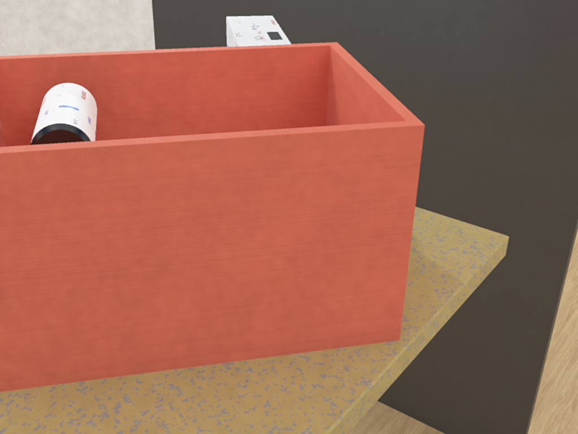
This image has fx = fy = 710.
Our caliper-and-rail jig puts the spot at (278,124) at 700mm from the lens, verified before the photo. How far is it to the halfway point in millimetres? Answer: 350mm
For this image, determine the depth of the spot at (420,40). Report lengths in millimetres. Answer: 1025mm
